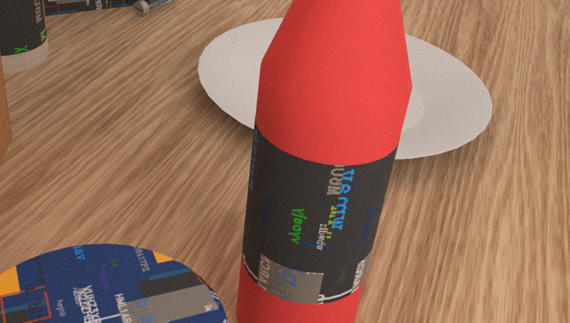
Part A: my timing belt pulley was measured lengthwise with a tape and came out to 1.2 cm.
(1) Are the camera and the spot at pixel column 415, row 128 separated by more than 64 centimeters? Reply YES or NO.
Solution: NO
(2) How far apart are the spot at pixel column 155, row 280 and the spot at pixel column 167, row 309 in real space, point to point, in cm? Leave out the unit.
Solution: 1.1
